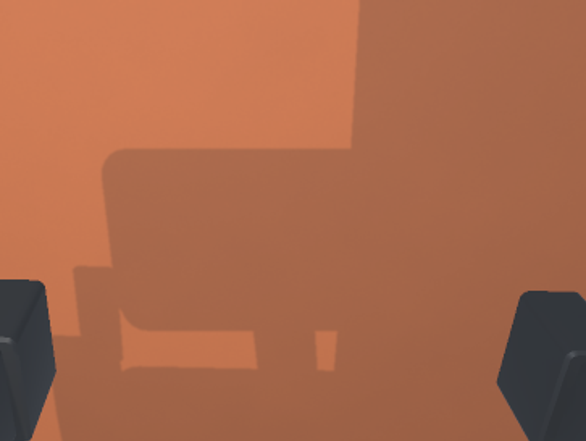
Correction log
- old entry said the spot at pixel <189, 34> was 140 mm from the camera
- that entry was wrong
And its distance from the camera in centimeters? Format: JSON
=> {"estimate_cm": 11.7}
